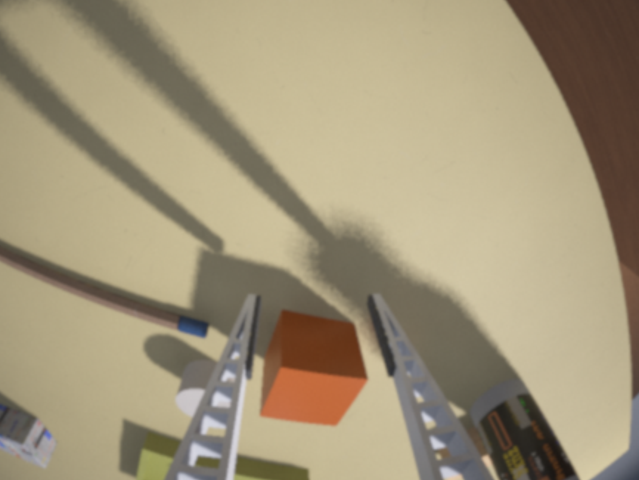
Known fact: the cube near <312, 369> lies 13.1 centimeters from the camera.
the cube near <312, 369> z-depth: 13.1 centimeters
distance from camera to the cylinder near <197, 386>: 15.6 centimeters
